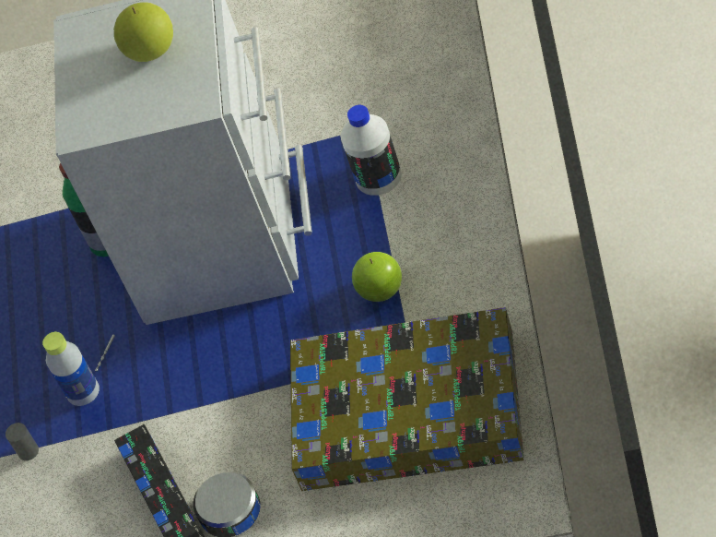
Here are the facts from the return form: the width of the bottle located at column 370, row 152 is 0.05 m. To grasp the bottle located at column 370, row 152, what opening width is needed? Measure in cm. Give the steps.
Physical span ≈ 5.0 cm (your figure)
There's nothing to calculate: the width is 5.0 cm.
